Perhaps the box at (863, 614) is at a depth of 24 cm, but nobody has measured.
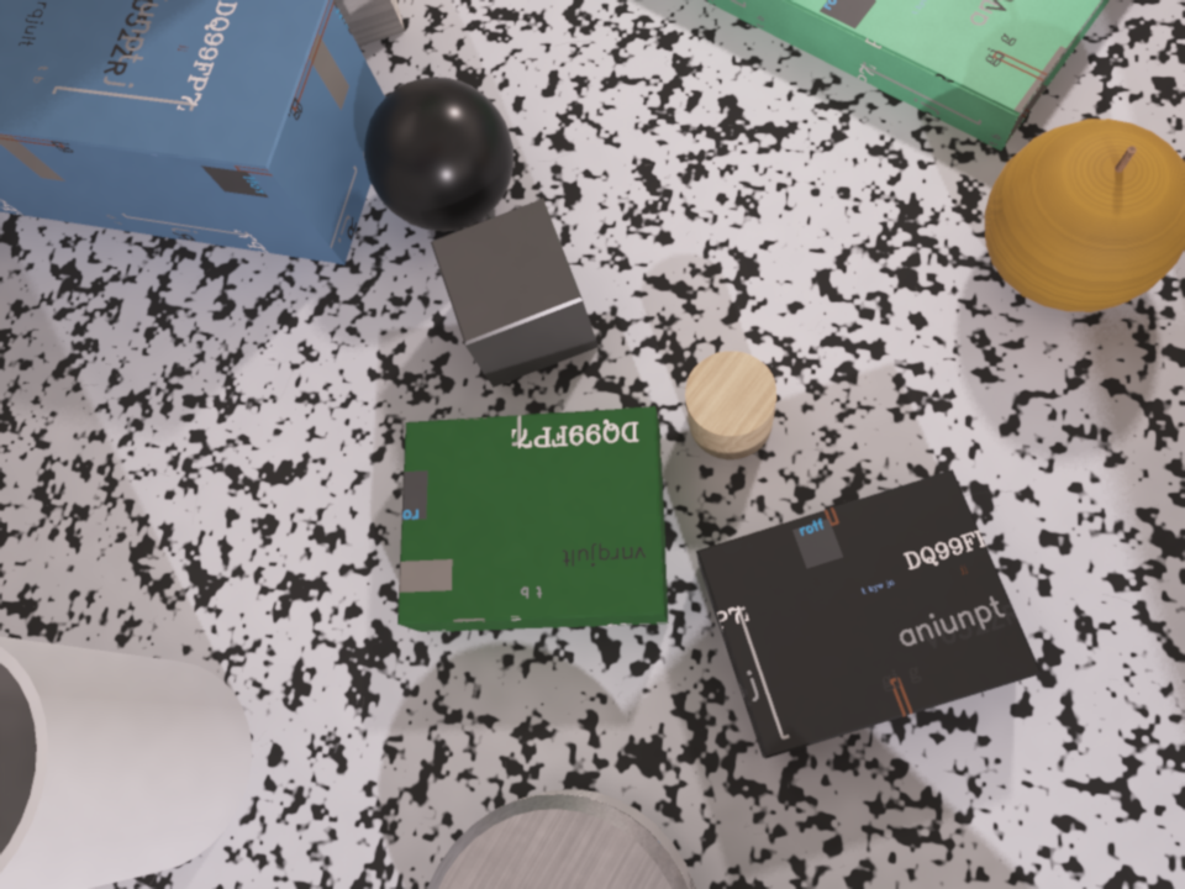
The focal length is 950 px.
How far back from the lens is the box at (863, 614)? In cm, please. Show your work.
Actual size ≈ 8.7 cm
Edge pixels: (729, 656), (996, 571)
Apparent size = √((996 − 729)² + (656 − 571)²) = 280 px
Depth = focal length × actual size ÷ apparent size = 950 × 8.7 ÷ 280 = 29.5 cm
